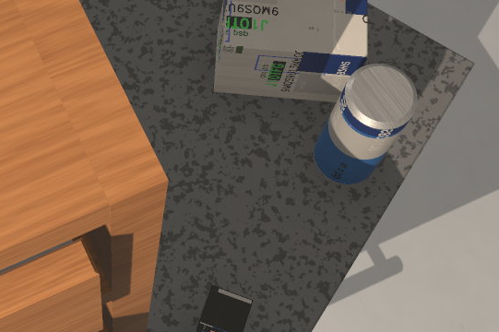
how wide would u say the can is 0.051 m.
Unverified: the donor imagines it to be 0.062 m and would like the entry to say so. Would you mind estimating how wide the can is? 0.051 m.
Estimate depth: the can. 0.736 m.
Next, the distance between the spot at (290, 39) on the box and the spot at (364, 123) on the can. 0.104 m.
